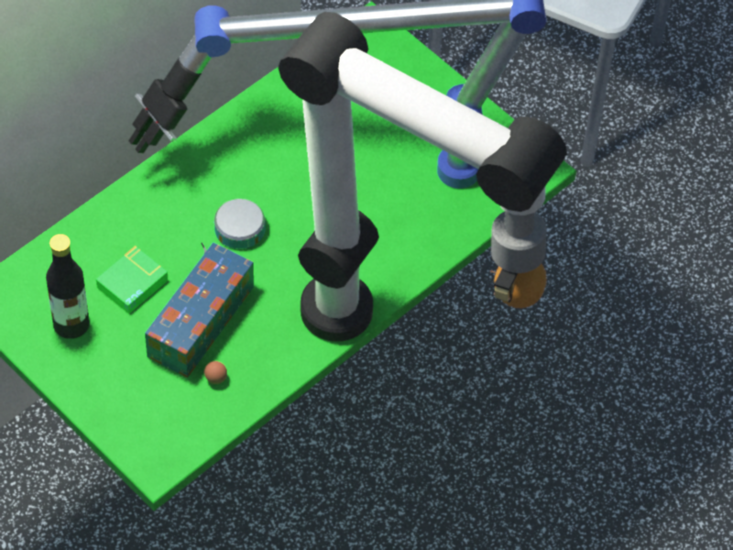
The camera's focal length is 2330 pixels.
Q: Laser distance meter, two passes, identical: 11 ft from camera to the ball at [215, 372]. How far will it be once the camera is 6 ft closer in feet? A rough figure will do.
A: 5 ft
